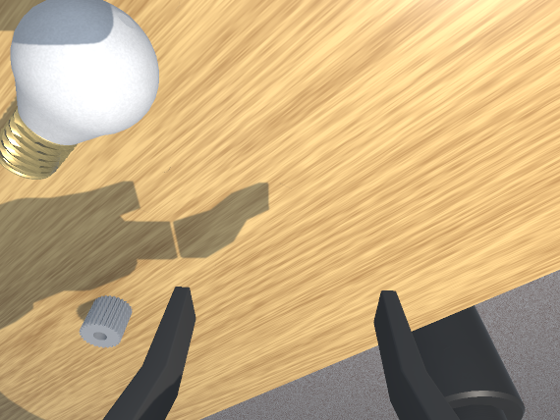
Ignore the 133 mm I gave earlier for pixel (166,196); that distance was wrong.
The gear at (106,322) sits 247 mm from the camera.
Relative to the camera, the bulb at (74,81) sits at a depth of 123 mm.
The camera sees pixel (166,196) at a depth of 211 mm.
